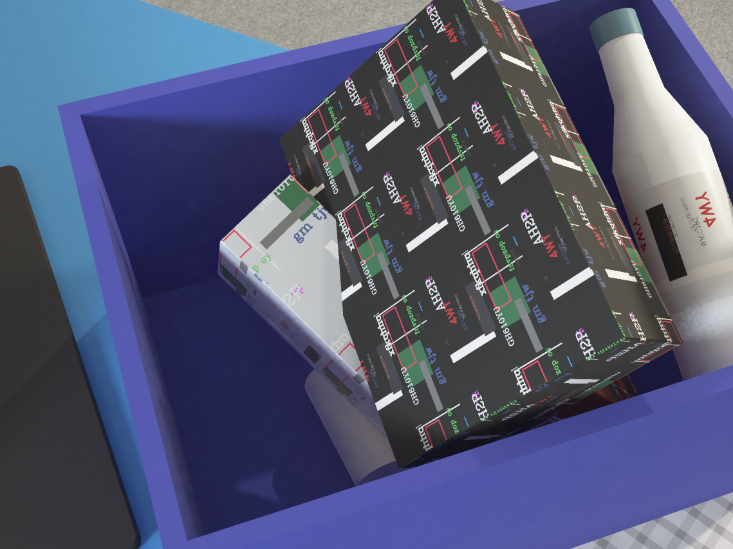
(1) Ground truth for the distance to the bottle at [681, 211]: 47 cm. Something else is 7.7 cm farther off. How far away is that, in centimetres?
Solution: 54.7
